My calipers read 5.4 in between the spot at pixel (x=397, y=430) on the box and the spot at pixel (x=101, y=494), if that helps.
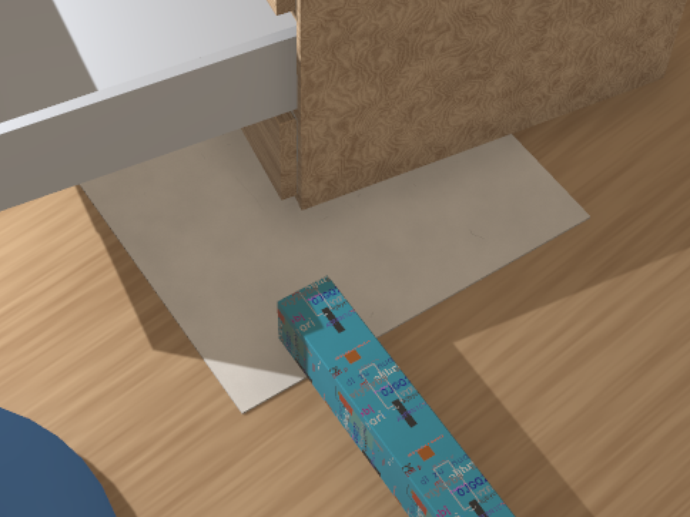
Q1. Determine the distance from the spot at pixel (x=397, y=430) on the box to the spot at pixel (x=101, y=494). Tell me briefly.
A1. Using the given value, 5.4 in.

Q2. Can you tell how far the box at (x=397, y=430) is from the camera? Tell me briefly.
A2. 25.8 in.

